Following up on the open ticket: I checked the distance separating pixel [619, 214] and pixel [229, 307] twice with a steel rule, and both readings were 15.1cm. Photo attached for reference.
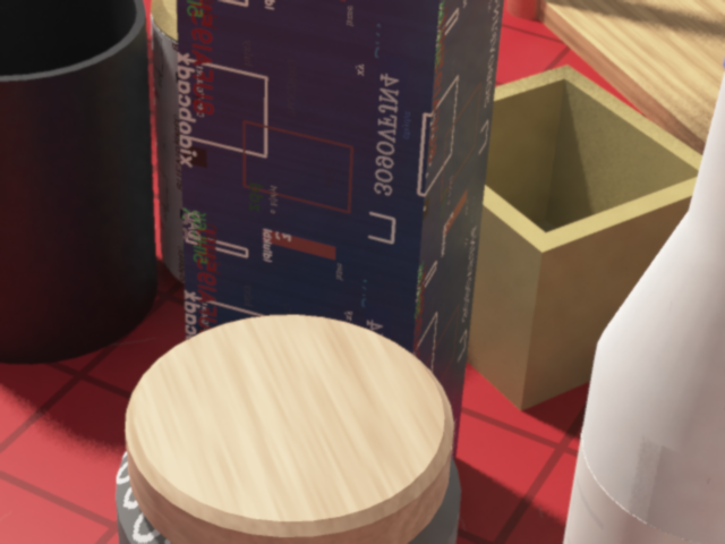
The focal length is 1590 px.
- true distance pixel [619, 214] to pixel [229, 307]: 15.1cm
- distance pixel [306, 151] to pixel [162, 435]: 11.7cm
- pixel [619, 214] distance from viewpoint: 52.8cm
